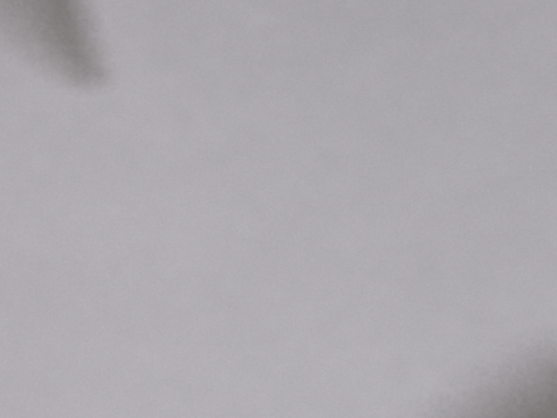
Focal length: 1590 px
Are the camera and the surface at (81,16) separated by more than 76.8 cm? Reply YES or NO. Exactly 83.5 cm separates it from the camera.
YES
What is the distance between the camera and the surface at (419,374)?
61.2 cm
